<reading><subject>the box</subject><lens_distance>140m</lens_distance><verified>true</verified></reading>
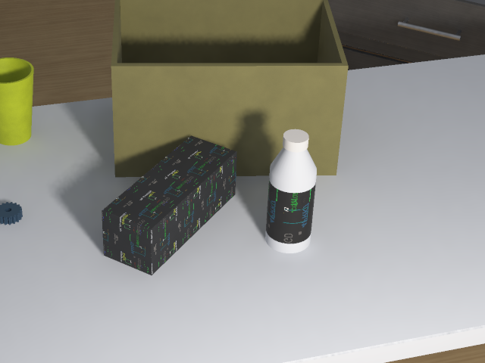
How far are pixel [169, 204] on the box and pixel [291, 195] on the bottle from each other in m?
0.15m
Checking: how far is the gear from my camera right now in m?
1.35m
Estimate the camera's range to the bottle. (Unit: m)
1.27m
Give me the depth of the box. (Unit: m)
140m can't be right. It looks like about 1.28m.
